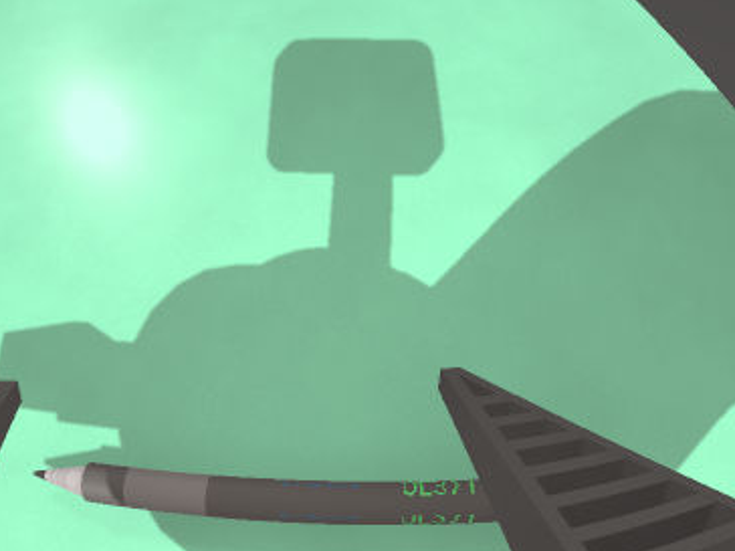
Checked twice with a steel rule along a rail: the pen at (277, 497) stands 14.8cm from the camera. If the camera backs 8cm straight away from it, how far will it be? 22.8cm
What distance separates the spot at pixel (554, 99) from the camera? 21.6cm
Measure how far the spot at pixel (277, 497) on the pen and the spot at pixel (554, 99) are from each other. 16.4cm
